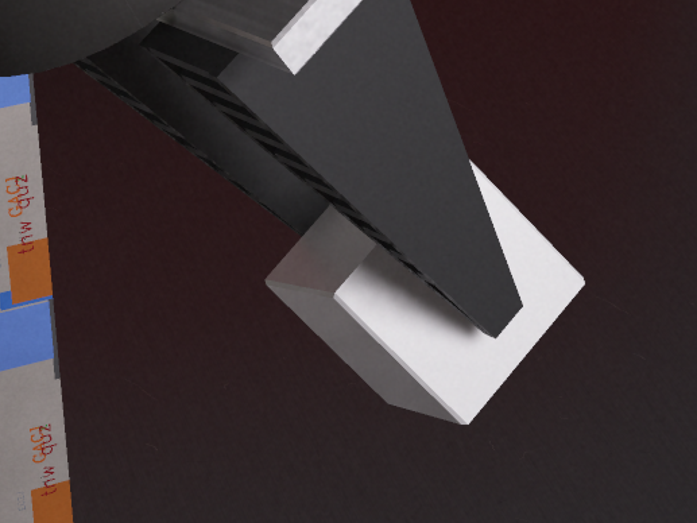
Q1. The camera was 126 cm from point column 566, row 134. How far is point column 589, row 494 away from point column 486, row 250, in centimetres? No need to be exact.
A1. 52

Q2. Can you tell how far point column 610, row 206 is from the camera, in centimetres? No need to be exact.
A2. 119

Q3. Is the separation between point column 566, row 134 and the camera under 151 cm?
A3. yes

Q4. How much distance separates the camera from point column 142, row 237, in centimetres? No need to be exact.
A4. 118

